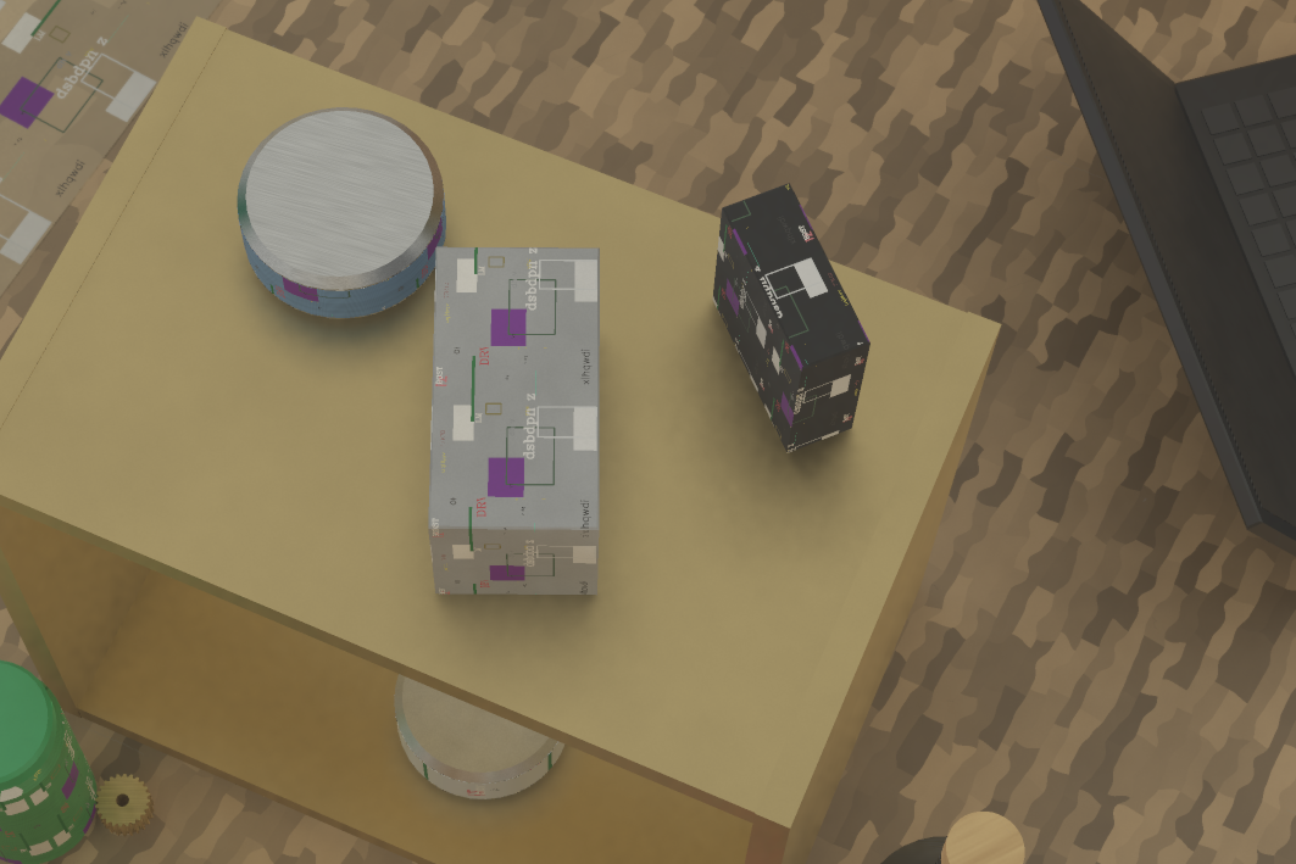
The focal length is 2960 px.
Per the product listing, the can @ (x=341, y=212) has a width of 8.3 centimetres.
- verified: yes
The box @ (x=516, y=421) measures 6.3 centimetres across.
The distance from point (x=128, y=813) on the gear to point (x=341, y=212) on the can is 37.6 centimetres.
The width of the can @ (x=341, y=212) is 8.3 centimetres.
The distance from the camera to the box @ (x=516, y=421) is 112.1 centimetres.
